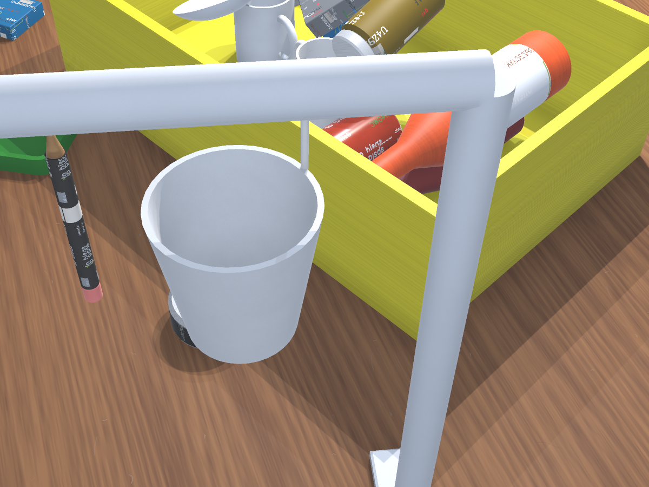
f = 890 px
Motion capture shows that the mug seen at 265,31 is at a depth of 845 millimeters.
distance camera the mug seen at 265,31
845 millimeters.
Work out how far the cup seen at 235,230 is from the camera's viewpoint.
342 millimeters.
